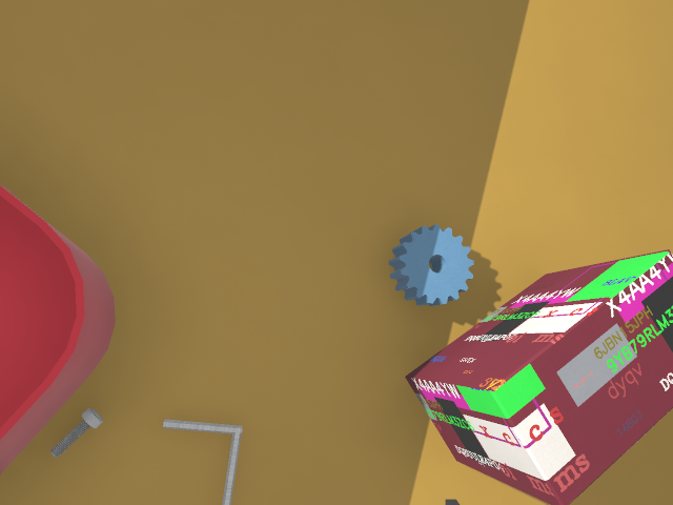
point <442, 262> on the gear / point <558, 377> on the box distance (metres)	0.079
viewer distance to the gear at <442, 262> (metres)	0.236
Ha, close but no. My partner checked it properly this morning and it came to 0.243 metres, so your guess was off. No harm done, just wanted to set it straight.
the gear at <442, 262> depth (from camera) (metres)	0.243
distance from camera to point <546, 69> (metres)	0.29
